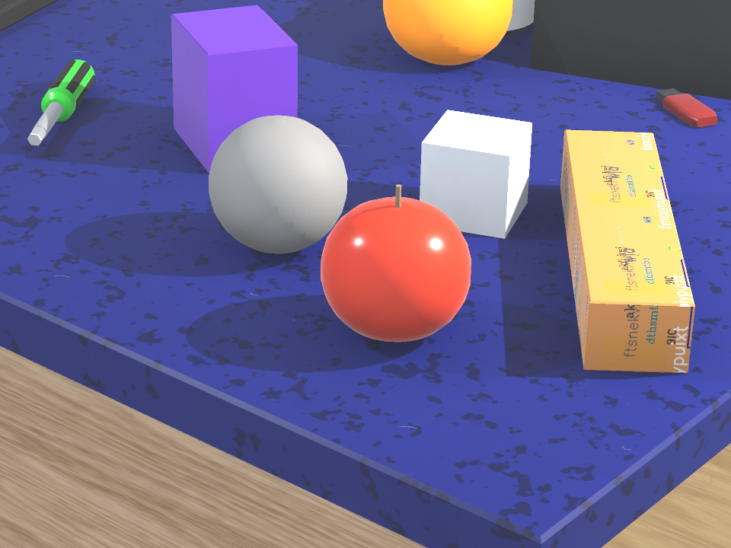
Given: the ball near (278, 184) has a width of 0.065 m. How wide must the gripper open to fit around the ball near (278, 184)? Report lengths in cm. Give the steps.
Actual size ~ 6.5 cm (from the question)
Answer: 6.5 cm
